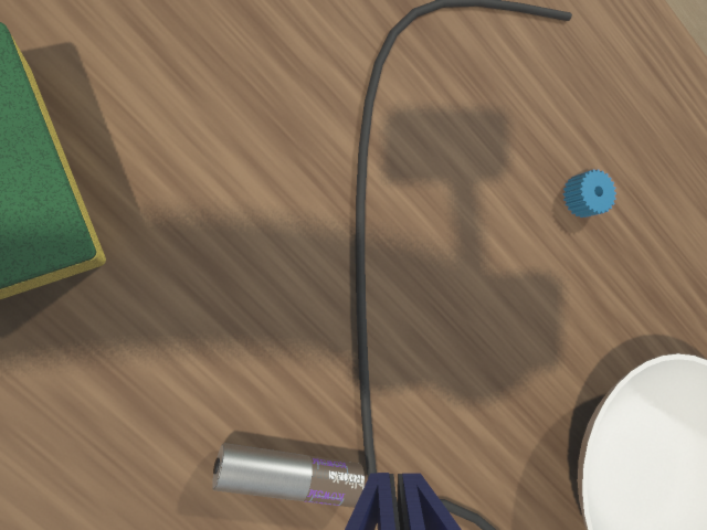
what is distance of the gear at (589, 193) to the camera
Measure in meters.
0.325 m
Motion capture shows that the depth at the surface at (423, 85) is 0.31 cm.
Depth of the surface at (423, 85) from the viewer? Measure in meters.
I think there's been a mix-up: it looks like 0.312 m, not 0.31 cm.
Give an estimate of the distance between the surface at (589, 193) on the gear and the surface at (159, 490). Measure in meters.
0.288 m
